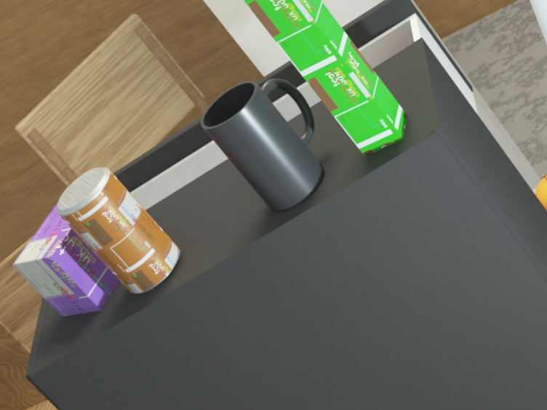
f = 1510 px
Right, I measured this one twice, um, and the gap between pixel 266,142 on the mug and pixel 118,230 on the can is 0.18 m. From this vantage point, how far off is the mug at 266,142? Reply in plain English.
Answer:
The depth is 1.46 m.
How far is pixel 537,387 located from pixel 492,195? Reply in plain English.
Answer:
Straight line: 0.24 m.
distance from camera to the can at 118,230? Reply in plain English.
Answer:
That's 1.51 m.
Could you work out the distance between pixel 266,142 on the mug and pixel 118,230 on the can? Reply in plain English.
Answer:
The stated value is 0.18 m.
